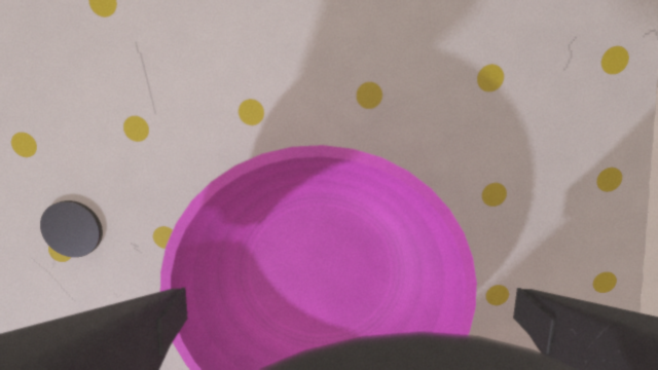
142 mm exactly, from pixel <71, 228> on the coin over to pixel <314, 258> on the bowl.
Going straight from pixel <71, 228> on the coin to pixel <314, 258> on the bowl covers 142 mm.
